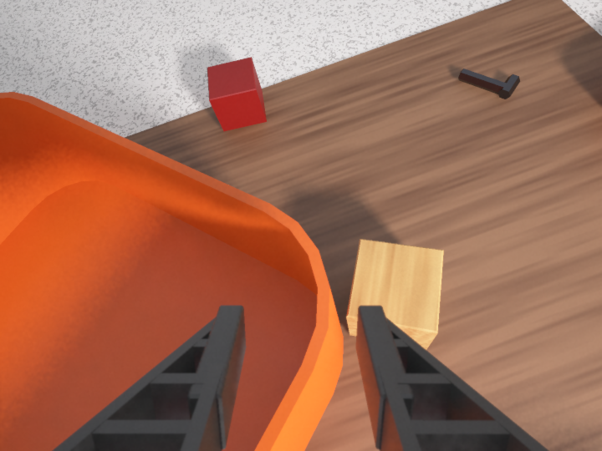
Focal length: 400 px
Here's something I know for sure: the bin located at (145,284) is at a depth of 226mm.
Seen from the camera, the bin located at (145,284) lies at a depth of 226mm.
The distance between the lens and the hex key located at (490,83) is 250mm.
